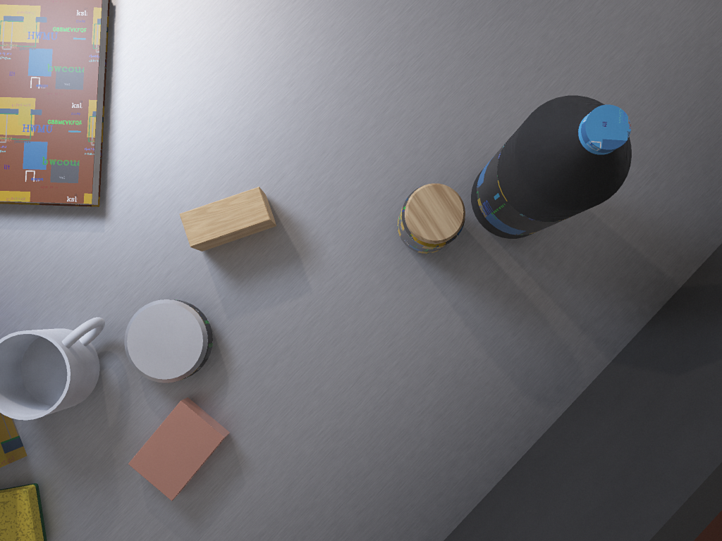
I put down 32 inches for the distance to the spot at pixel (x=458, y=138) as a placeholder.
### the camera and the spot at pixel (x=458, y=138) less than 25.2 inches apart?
No.

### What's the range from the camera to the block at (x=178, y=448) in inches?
29.7 inches.

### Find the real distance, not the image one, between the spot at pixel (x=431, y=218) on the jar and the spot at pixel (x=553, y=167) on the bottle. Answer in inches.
6.8 inches.

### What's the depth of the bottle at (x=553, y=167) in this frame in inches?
21.2 inches.

